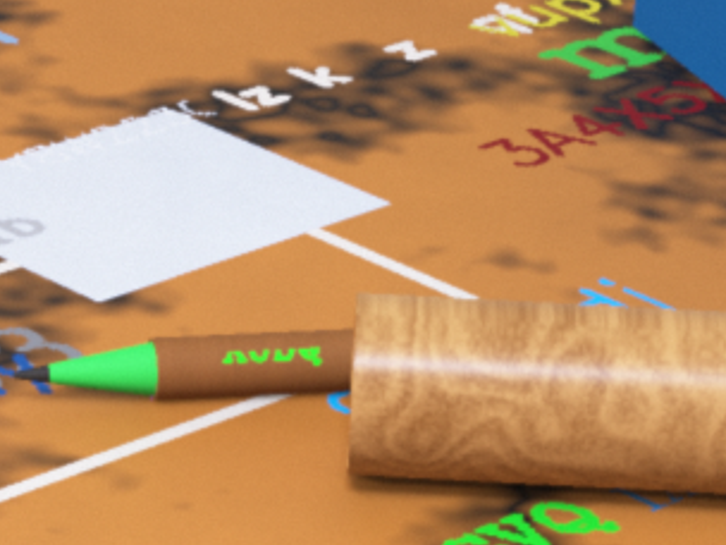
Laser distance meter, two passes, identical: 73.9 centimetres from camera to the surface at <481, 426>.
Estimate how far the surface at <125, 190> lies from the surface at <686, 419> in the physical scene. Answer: ~13.5 centimetres.
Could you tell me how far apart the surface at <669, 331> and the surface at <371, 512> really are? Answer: ~4.7 centimetres.
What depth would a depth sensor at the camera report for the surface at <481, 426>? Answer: 73.9 centimetres.
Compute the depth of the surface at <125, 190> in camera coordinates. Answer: ~84.4 centimetres.
